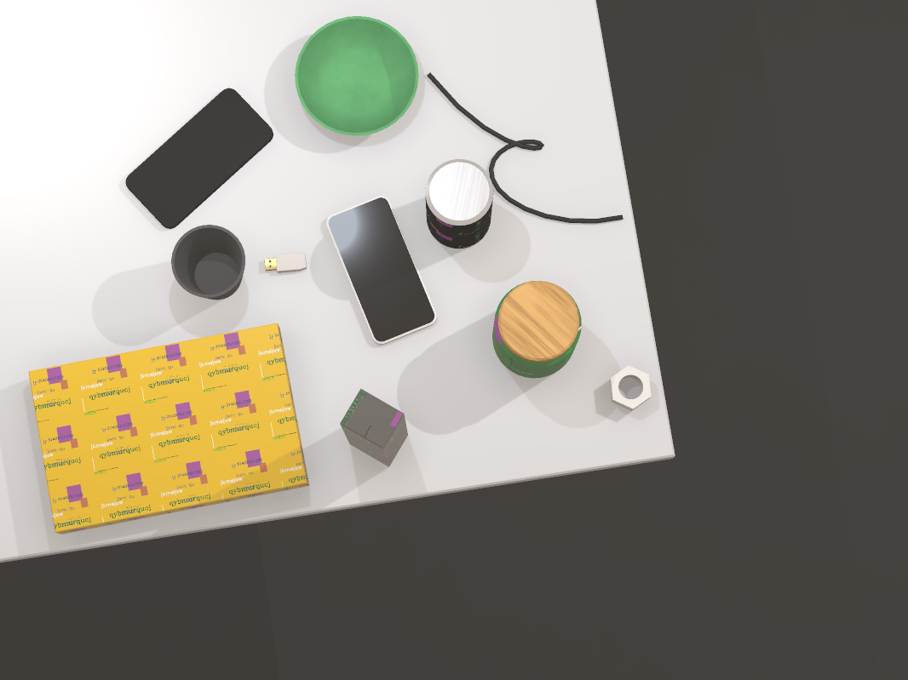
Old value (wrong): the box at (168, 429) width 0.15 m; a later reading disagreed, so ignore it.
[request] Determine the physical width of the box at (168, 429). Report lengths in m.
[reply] about 0.17 m
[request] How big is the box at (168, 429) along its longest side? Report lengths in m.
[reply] about 0.26 m
